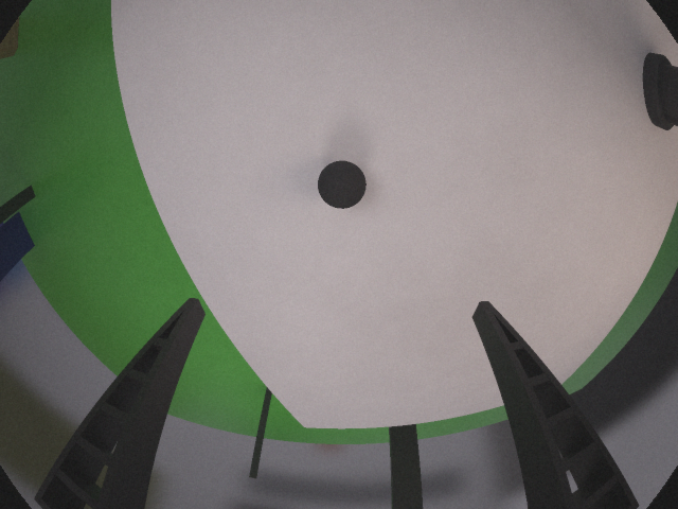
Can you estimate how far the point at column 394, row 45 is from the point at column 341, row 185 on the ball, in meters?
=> 0.096
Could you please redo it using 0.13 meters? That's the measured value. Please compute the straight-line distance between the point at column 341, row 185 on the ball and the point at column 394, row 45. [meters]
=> 0.13
